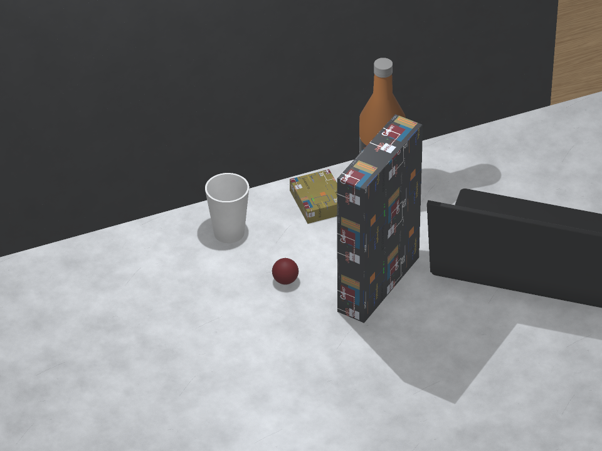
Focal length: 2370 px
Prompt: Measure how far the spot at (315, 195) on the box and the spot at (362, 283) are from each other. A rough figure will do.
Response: 1 foot

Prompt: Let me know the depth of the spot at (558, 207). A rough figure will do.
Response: 13 feet

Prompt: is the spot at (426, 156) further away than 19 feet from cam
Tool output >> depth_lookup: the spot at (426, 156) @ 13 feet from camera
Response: no

